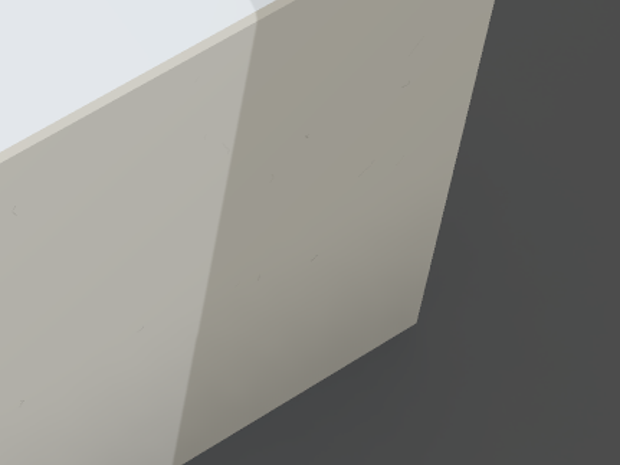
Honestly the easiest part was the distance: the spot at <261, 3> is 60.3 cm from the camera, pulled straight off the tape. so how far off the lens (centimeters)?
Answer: 60.3 cm
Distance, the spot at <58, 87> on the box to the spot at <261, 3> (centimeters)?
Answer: ~2.8 cm
